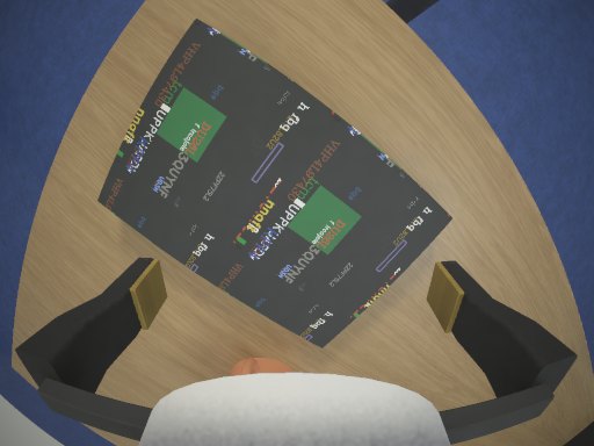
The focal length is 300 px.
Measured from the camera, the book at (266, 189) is 20.7cm away.
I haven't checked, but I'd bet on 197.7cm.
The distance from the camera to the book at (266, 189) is 20.7cm.
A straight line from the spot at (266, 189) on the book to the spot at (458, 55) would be 106.2cm long.
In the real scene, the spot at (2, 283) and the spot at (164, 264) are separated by 216.7cm, point to point.
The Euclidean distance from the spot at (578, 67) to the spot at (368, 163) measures 152.2cm.
